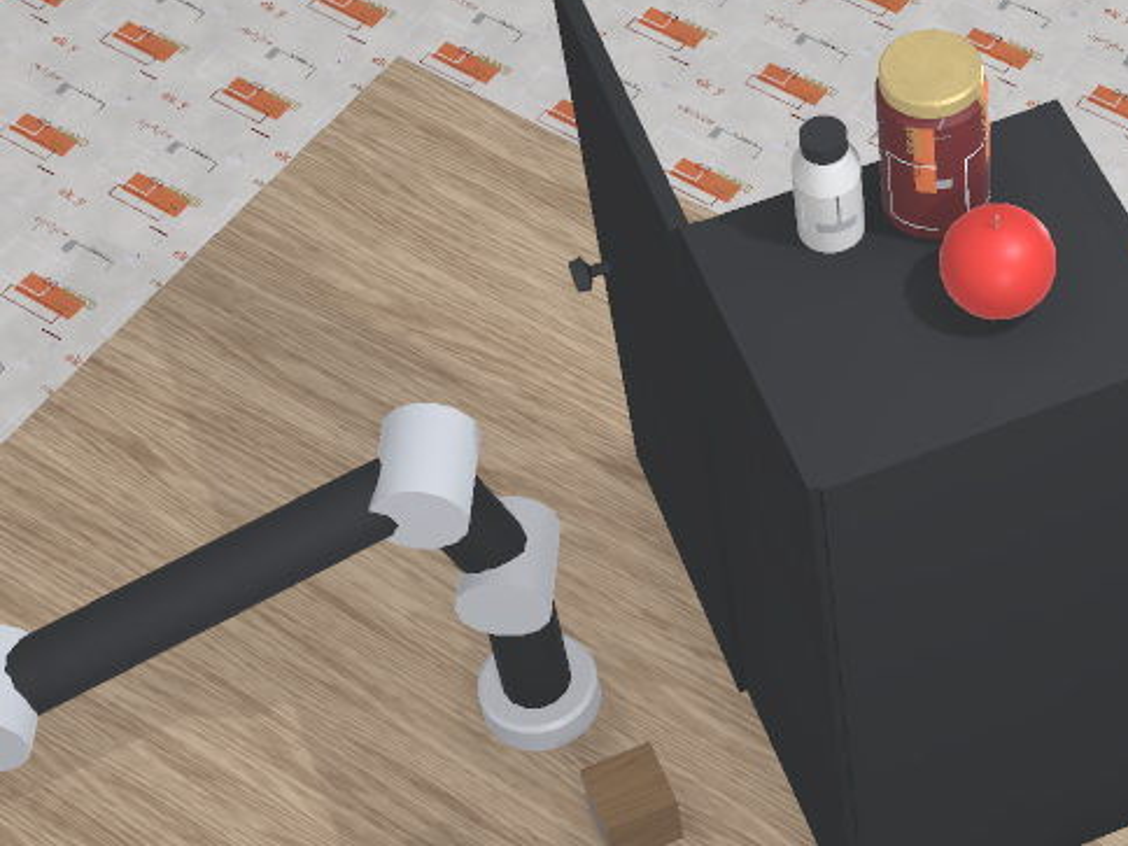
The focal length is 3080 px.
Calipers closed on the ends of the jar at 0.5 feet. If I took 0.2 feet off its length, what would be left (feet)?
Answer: 0.3 feet
